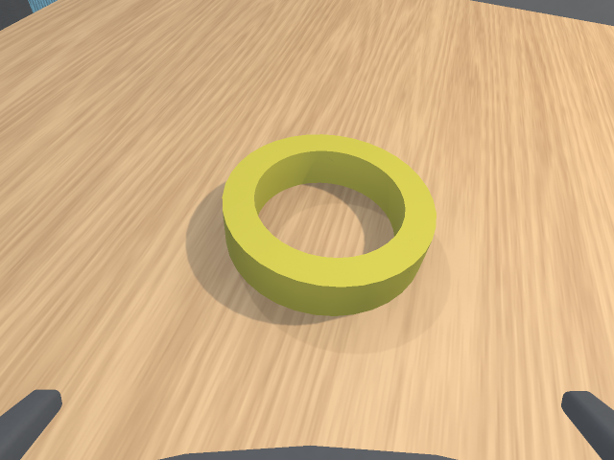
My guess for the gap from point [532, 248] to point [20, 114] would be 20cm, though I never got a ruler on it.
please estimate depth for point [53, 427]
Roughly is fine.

~16cm

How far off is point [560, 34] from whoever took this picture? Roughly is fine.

~43cm

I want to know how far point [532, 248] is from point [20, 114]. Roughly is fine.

~33cm

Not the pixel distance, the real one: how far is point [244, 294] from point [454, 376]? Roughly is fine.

~10cm

